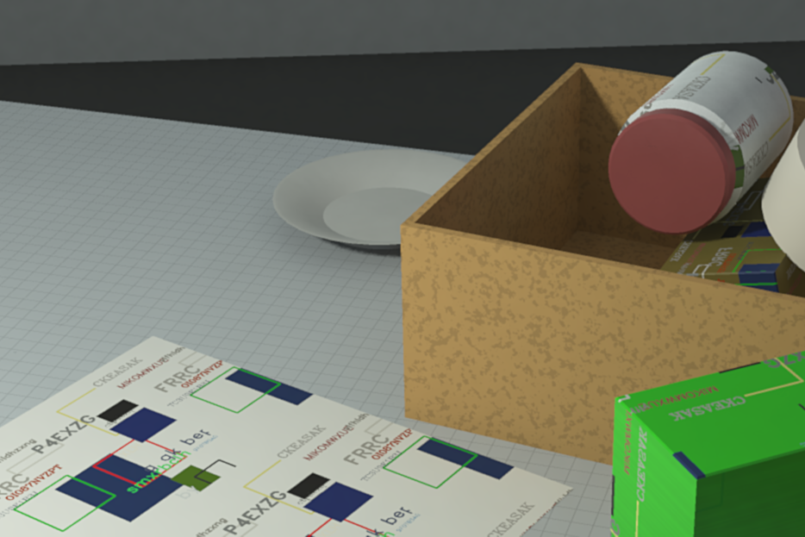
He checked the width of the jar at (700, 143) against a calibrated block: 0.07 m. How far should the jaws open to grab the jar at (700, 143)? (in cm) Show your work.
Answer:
True size = 7.0 cm (your figure)
No estimate is needed, so the answer is 7.0 cm.
